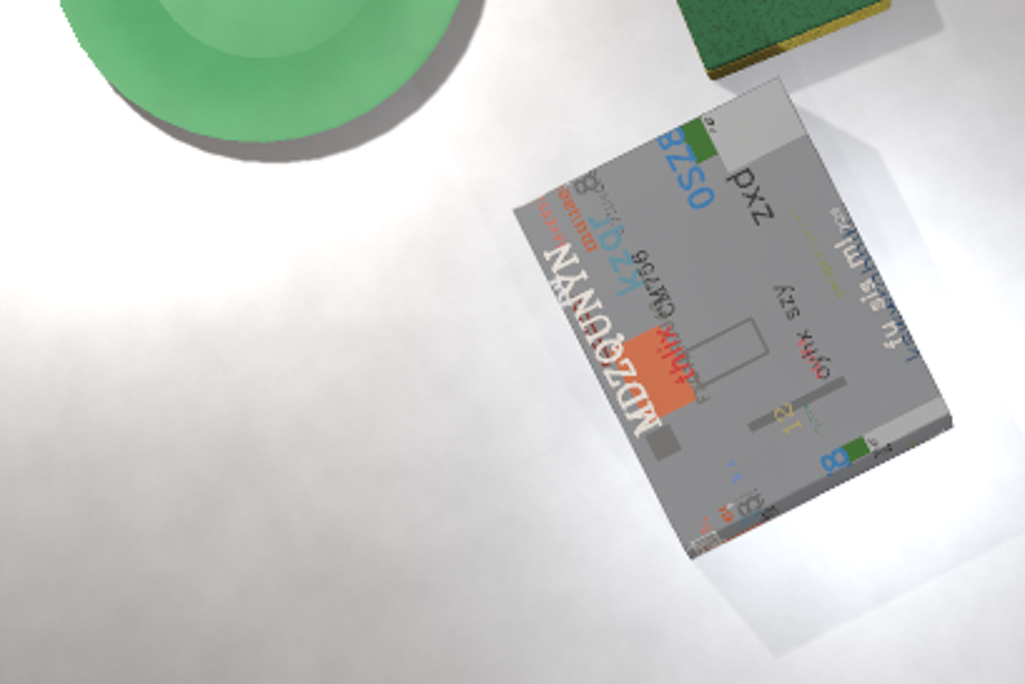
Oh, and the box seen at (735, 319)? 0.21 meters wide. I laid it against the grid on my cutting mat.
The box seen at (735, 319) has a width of 0.21 meters.
